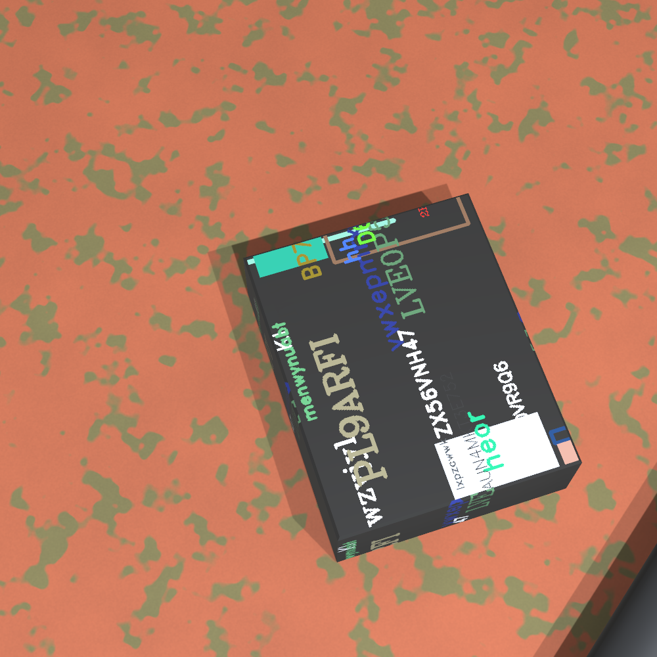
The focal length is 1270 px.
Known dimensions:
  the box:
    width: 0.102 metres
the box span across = 0.102 metres
